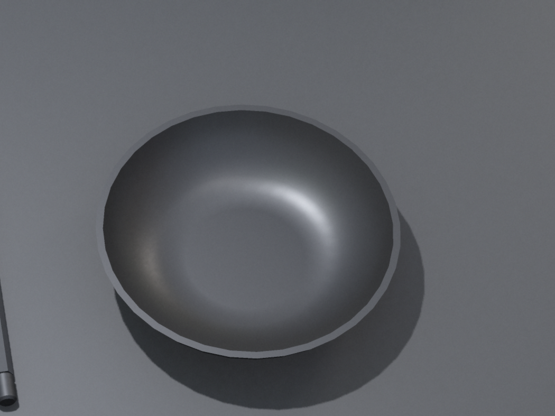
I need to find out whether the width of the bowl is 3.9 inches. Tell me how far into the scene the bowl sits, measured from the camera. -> Somewhere near 35.7 inches.
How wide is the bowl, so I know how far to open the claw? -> The bowl: about 4.9 inches.
